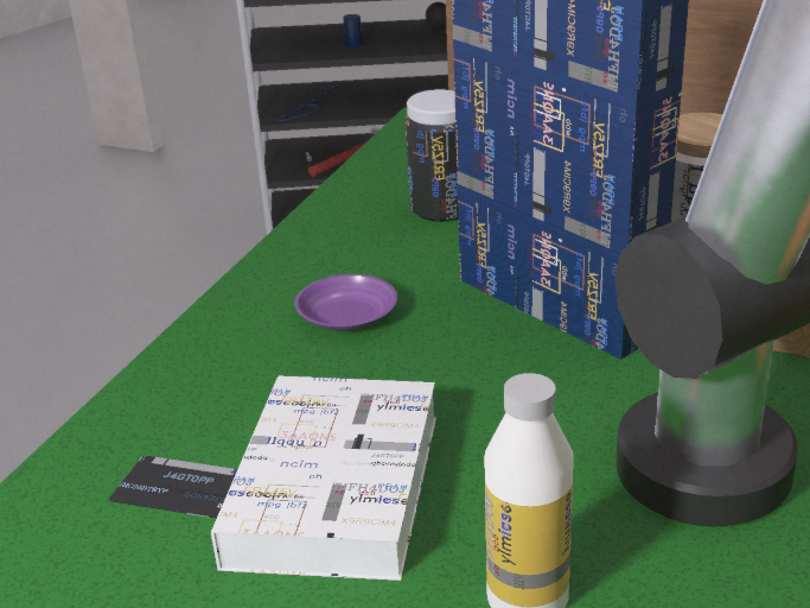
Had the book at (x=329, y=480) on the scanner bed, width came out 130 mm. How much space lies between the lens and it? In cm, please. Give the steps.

Actual span = 13.0 cm (as stated)
Edge pixels: (237, 471), (422, 481)
Span in pixels = √((422 − 237)² + (481 − 471)²) = 185 px
Focal length ≈ 1170 px
Distance from the camera = focal length × actual span / span in pixels = 1170 × 13.0 / 185 = 82.2 cm
